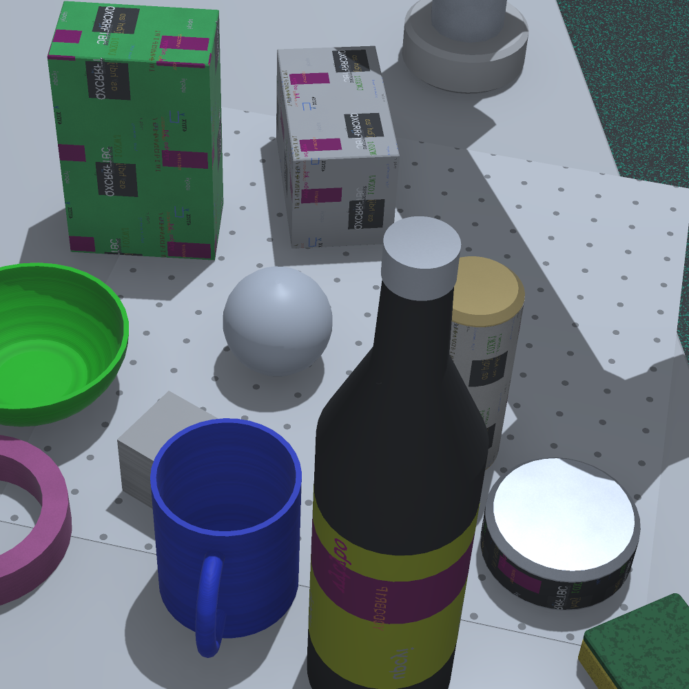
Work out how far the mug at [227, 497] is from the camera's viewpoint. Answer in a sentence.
I'd say 848 millimeters.
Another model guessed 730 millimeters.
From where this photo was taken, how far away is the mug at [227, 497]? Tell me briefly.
848 millimeters.
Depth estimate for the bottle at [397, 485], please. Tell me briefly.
Roughly 646 millimeters.
